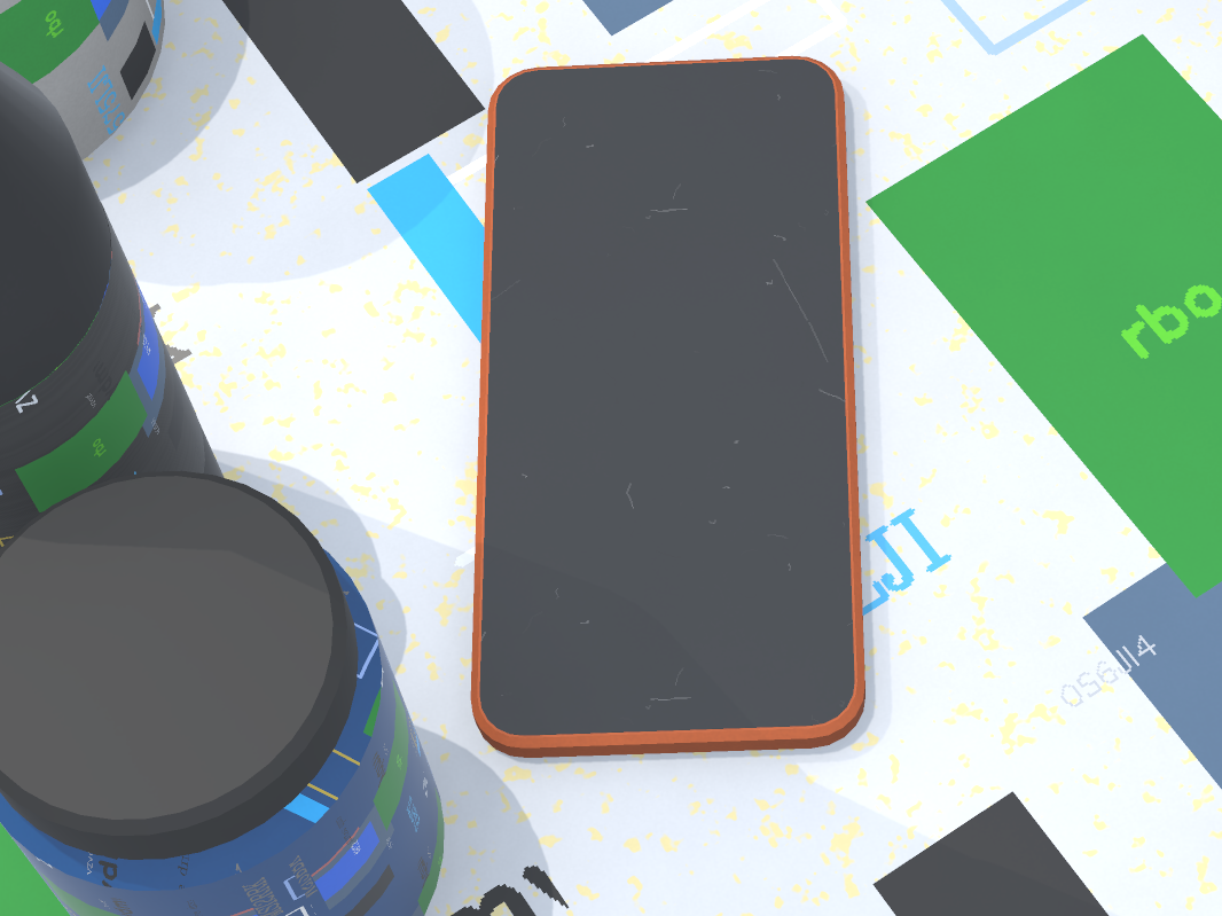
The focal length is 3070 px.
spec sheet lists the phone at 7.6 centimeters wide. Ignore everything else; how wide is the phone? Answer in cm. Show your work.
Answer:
Actual span ≈ 7.6 cm (as stated)
So the width is 7.6 cm.
